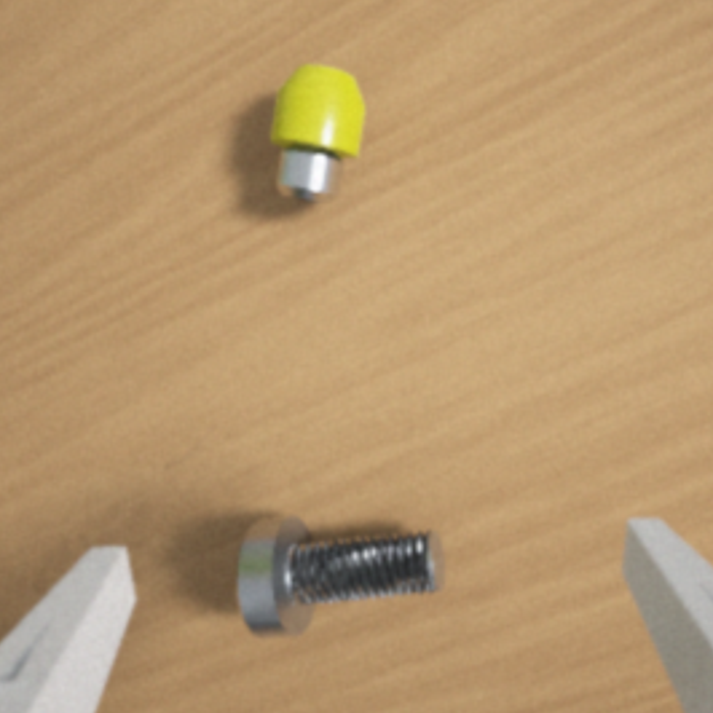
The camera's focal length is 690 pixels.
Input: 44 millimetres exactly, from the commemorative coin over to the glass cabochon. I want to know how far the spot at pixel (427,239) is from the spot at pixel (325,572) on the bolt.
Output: 92 millimetres
